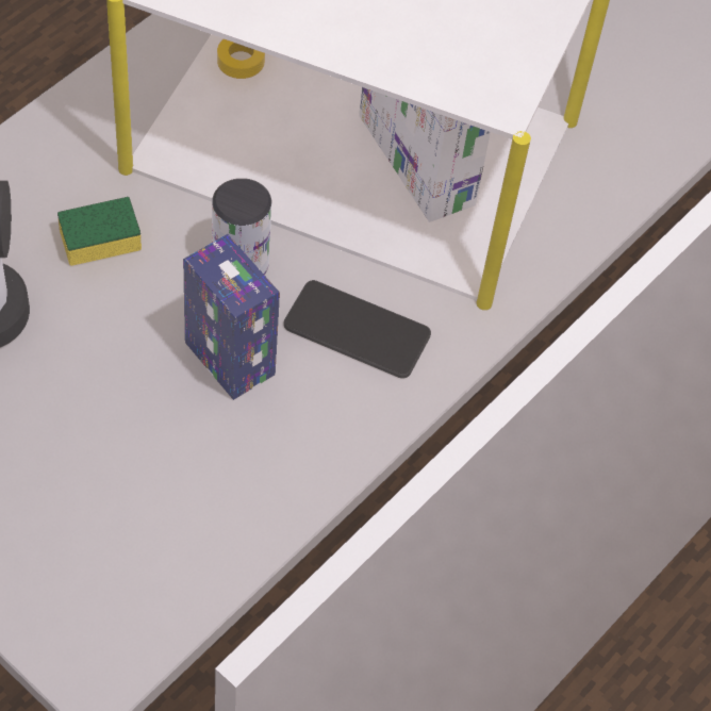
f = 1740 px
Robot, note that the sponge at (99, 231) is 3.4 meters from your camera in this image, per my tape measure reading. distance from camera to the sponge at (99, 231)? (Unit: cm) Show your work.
Depth = 340.0 cm (given)
Answer: 340.0 cm
